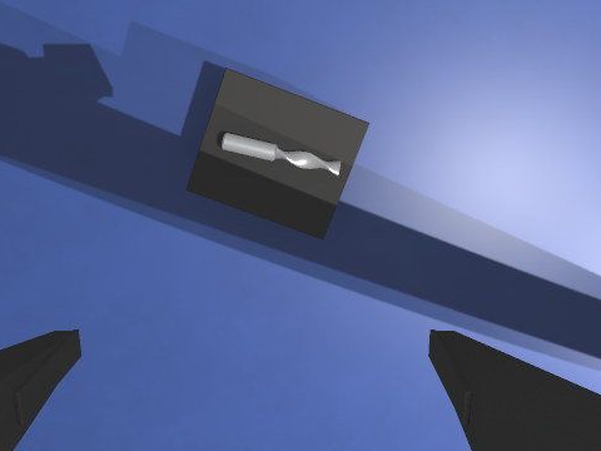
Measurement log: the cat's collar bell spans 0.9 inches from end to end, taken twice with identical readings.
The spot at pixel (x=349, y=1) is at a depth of 16 inches.
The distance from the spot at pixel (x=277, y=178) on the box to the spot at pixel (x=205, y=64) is 4.5 inches.
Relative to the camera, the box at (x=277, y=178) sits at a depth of 15.4 inches.
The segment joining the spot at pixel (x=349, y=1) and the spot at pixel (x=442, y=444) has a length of 16.4 inches.
